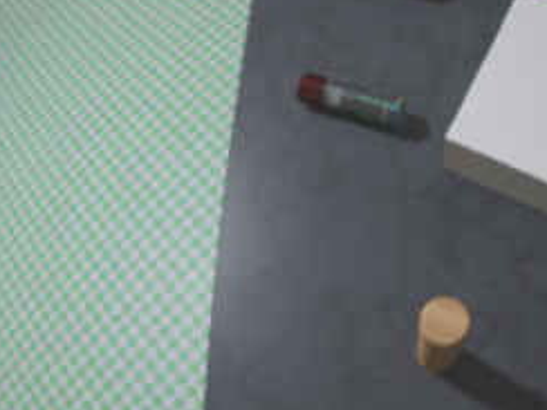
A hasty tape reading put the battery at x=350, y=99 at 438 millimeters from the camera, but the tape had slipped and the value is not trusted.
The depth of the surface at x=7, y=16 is 1872 millimeters.
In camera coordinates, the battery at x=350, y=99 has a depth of 348 millimeters.
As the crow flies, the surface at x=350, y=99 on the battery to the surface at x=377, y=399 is 185 millimeters.
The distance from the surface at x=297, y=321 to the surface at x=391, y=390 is 68 millimeters.
